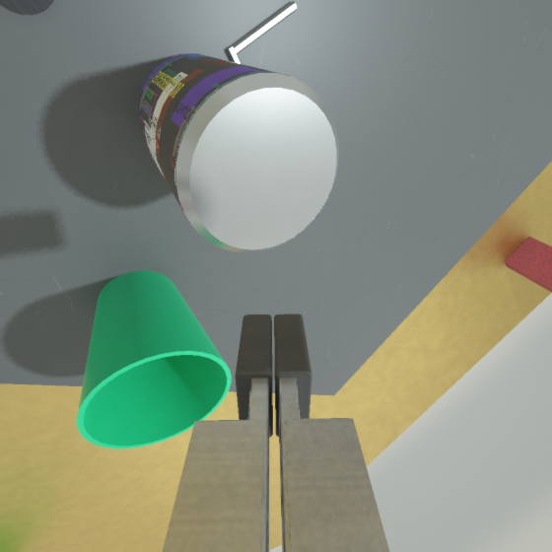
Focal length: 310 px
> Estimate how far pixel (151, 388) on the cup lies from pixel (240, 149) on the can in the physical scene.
~7.9 inches
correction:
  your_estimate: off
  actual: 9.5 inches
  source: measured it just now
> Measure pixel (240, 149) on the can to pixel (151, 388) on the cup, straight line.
9.5 inches
